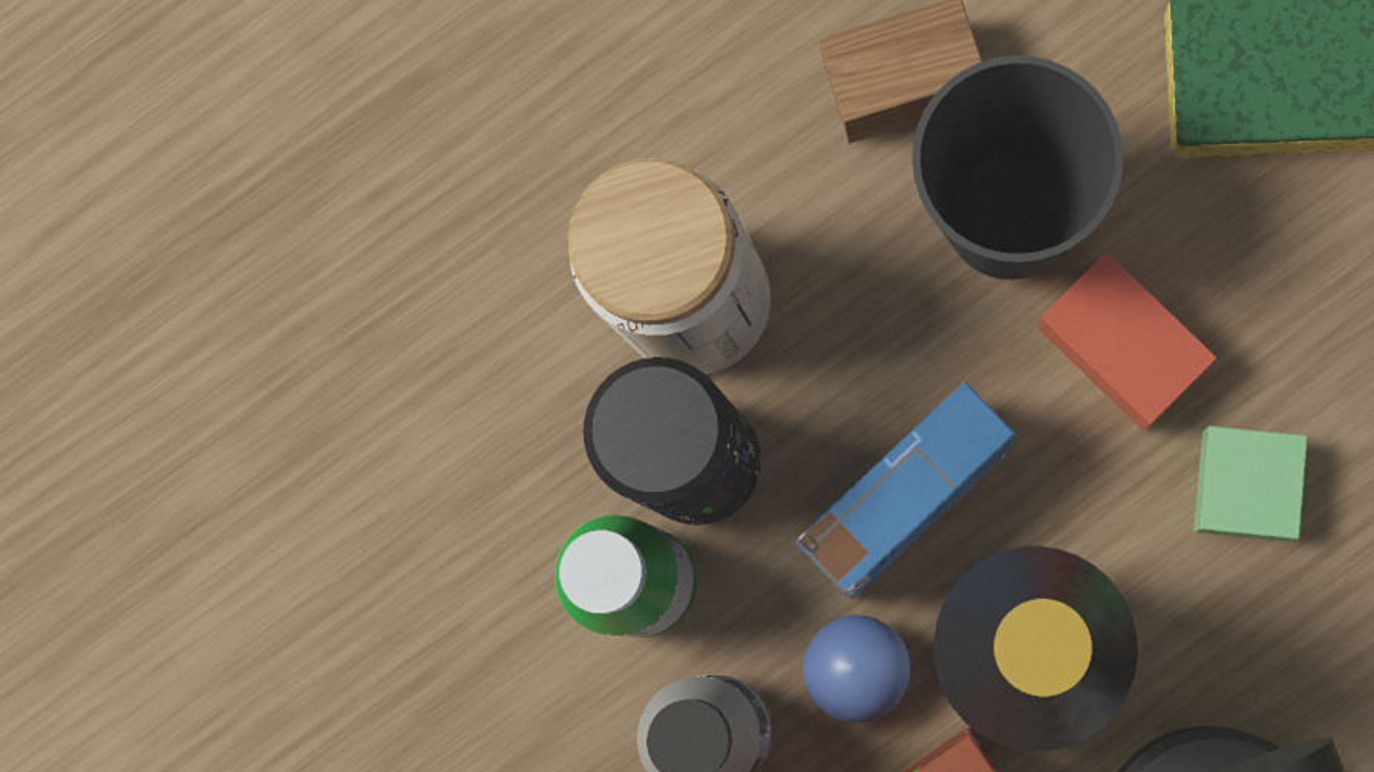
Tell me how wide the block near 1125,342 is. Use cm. roughly 4.1 centimeters
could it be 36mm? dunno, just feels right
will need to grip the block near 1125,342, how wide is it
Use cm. roughly 4.1 centimeters
